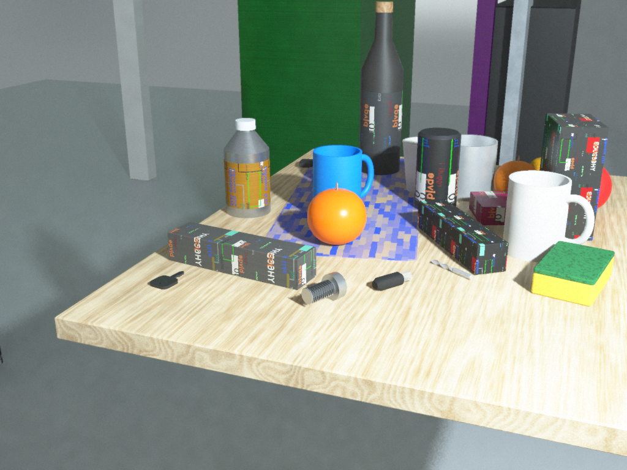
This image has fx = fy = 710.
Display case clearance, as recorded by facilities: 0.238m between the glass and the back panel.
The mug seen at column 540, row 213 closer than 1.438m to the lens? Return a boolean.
True
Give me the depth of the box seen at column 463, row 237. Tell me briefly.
Its depth is about 0.913m.
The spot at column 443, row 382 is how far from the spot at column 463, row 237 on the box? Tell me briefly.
0.29m or so.
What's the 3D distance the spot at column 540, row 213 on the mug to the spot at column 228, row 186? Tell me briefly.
Somewhere around 0.46m.
